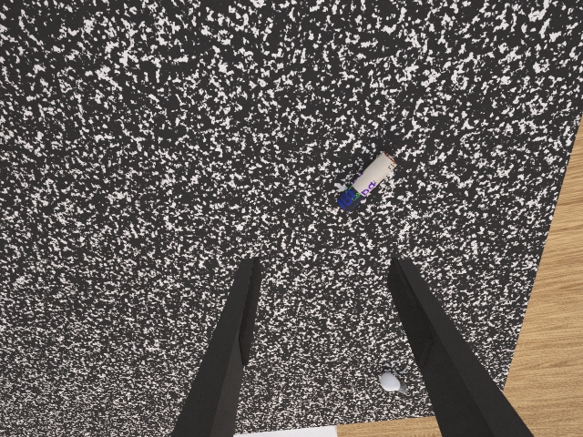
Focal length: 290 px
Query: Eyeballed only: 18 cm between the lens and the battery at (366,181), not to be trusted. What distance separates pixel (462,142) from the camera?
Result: 21.4 cm
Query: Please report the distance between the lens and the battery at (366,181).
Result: 21.6 cm
